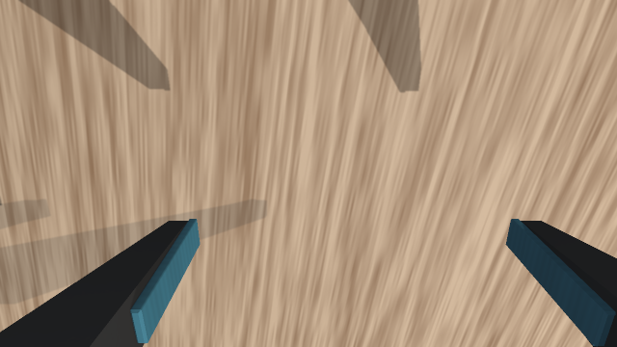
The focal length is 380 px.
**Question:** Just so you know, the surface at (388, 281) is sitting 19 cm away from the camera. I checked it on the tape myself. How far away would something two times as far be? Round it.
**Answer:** 38 cm.

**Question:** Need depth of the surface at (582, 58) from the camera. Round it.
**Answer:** 15 cm.

